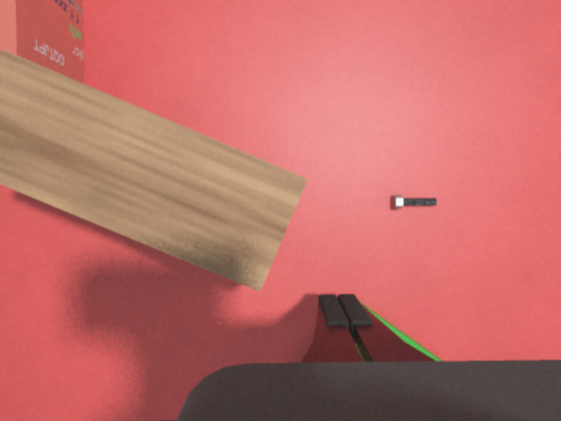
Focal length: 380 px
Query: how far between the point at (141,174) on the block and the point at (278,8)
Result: approx. 10.9 centimeters
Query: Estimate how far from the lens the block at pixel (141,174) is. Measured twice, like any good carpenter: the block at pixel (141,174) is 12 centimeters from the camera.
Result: 12 centimeters
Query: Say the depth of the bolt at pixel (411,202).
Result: approx. 17.4 centimeters
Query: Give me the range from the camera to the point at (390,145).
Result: approx. 17.7 centimeters
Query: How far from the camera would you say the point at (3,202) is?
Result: approx. 17.8 centimeters
